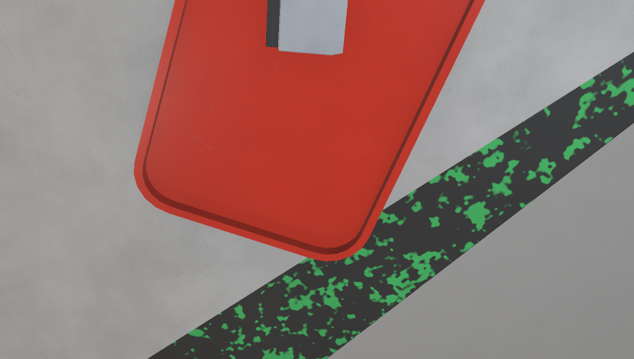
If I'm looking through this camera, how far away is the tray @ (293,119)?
35.7 centimeters
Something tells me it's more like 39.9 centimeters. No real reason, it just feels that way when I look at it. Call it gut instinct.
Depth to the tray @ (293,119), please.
35.7 centimeters
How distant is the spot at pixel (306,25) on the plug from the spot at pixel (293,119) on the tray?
6 centimeters
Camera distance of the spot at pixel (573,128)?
35.9 centimeters
